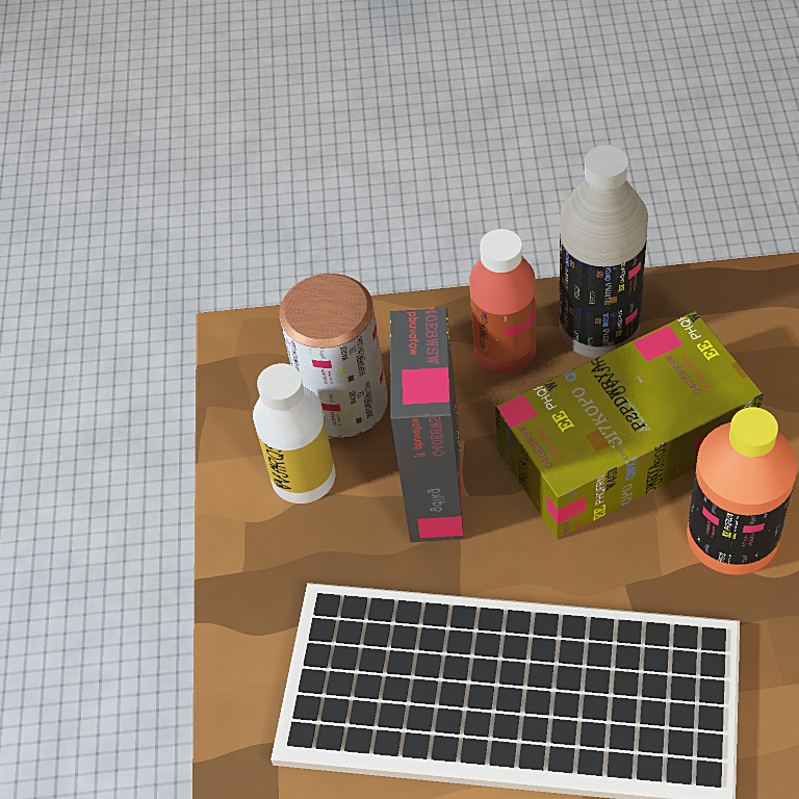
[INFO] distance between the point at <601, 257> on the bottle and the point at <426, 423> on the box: 0.202 m
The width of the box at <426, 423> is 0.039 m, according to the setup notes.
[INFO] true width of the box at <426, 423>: 0.039 m
